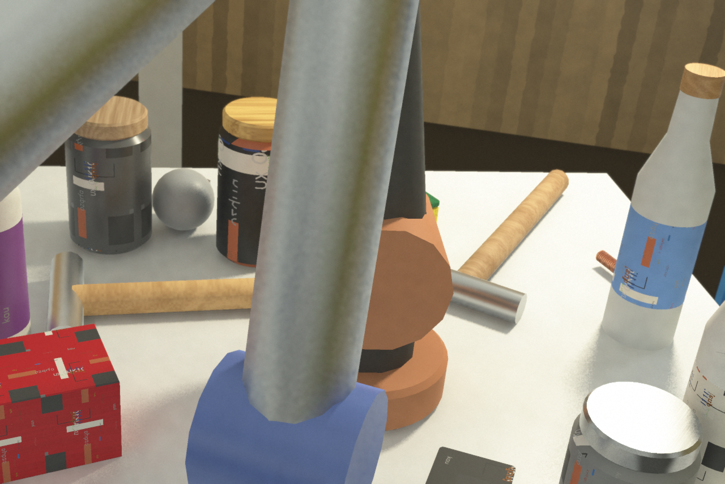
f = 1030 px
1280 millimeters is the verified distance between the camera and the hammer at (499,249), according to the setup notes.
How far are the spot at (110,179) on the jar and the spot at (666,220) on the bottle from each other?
roughly 624 millimeters
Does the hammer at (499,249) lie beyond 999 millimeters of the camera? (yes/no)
yes
